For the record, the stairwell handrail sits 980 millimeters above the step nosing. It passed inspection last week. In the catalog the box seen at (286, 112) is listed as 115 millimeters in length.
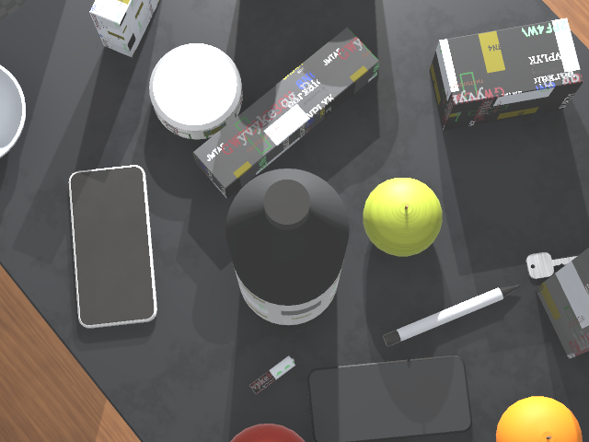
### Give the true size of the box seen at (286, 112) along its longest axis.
115 millimeters end to end.

